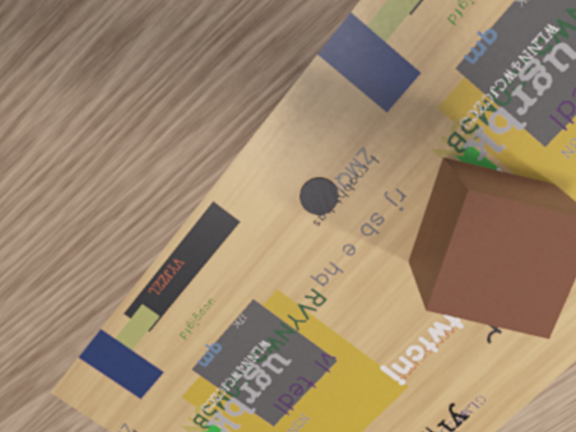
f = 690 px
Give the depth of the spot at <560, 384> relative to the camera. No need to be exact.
39cm
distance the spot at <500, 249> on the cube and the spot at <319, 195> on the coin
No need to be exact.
10cm
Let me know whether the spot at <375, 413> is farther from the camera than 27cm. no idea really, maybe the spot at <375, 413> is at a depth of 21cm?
yep
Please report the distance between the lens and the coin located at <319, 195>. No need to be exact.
36cm
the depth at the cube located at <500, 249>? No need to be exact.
31cm
